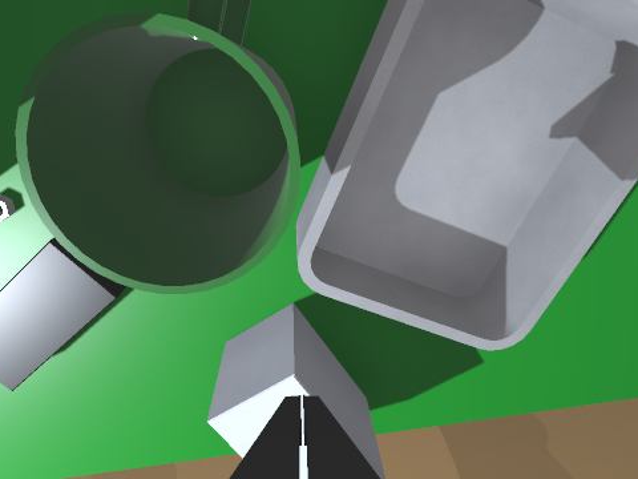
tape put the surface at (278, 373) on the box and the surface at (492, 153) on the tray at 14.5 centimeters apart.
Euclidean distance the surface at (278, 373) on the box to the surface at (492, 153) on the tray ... 14.5 centimeters
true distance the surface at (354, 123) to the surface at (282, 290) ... 10.8 centimeters
